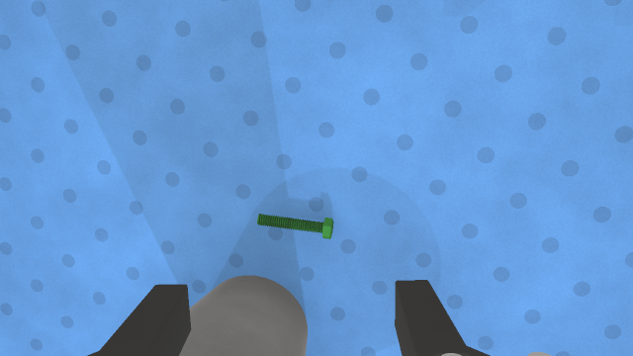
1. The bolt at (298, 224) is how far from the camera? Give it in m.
0.276 m.
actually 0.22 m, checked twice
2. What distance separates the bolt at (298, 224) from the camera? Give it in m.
0.22 m.
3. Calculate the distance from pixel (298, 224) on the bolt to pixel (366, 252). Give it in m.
0.029 m.
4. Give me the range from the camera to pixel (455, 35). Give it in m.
0.2 m.
